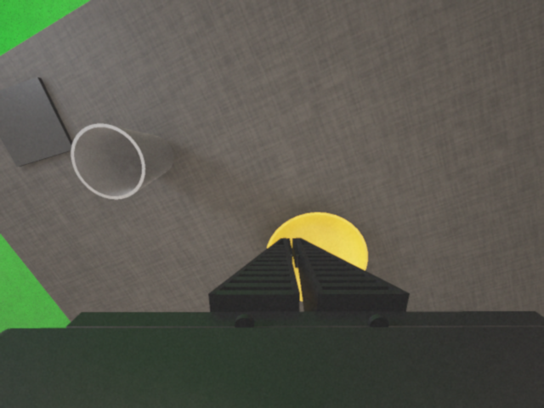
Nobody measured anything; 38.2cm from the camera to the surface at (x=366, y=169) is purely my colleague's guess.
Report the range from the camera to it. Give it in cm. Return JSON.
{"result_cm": 30.9}
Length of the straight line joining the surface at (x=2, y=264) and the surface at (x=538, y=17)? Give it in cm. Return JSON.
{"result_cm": 196}
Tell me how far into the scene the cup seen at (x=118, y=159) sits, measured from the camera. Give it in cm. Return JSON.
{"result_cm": 28.5}
